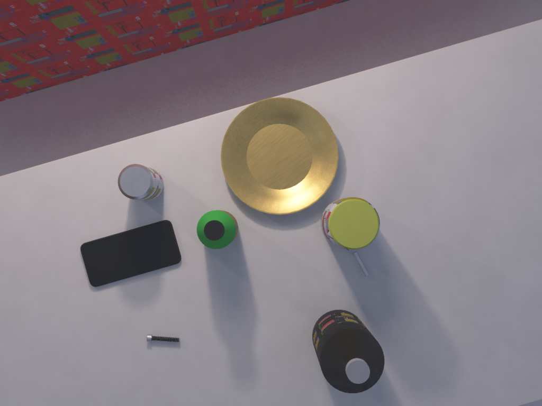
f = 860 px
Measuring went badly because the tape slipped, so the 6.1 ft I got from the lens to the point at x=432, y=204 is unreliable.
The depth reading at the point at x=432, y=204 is 4.6 ft.
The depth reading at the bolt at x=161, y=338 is 4.6 ft.
